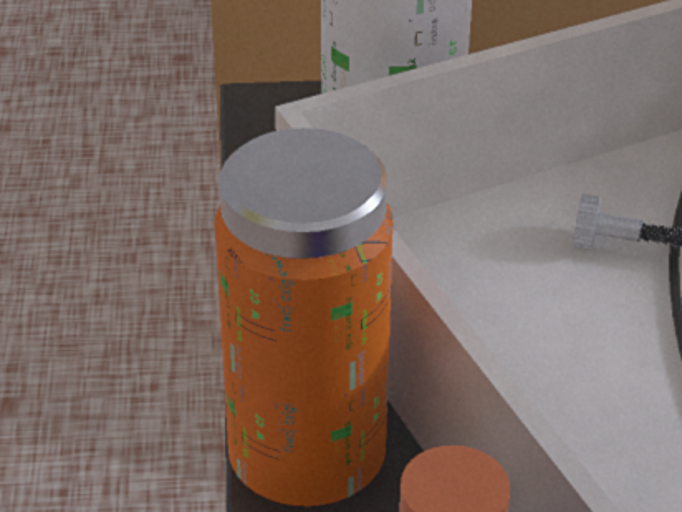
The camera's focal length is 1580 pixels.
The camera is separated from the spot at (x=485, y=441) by 0.552 meters.
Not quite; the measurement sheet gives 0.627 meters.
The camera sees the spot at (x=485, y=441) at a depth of 0.627 meters.
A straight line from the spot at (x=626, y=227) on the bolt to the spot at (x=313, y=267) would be 0.251 meters long.
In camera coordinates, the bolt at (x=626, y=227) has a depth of 0.779 meters.
